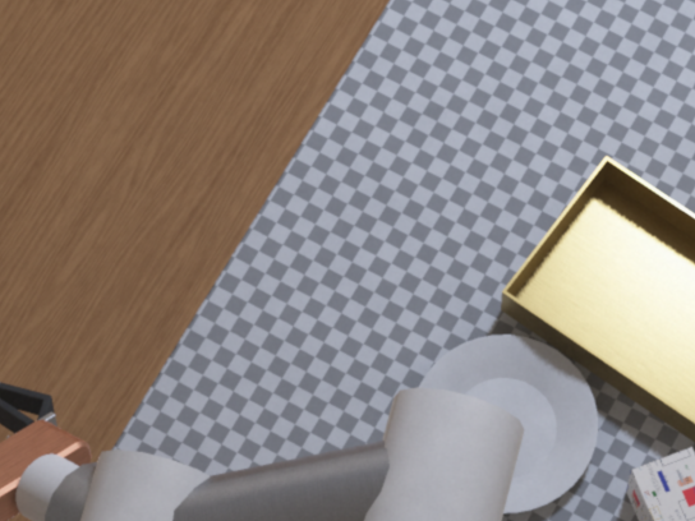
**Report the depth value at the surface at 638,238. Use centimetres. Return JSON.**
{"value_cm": 274}

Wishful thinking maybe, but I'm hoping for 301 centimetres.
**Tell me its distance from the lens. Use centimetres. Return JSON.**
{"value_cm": 274}

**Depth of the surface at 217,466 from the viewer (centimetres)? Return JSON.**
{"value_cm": 268}

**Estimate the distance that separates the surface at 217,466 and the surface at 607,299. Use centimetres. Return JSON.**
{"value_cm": 41}

